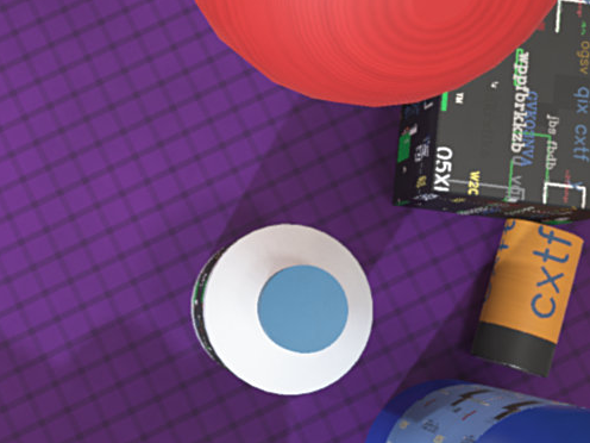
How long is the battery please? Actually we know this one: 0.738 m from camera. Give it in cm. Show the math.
Distance from the camera = 73.8 cm (given)
Edges: (508, 367), (546, 225)
Size in the image = √((546 - 508)² + (367 - 225)²) = 147 px
Focal length ≈ 1330 px
Actual size = distance from the camera × size in the image / focal length = 73.8 × 147 / 1330 = 8.2 cm
